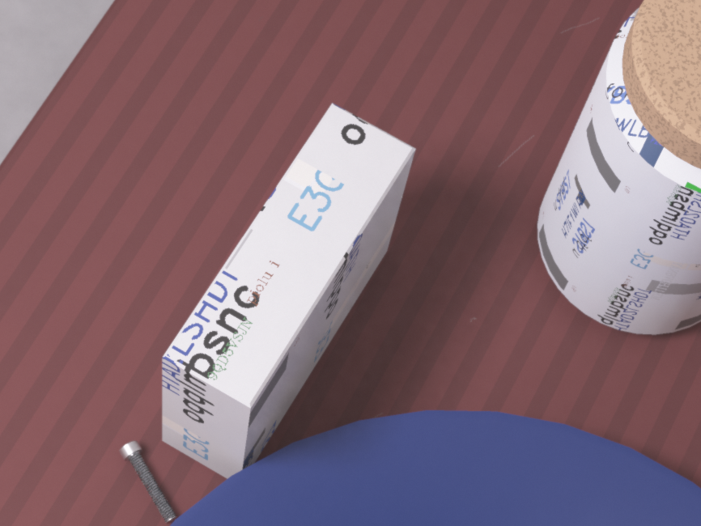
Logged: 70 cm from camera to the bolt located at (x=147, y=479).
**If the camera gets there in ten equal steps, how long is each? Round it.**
7 cm

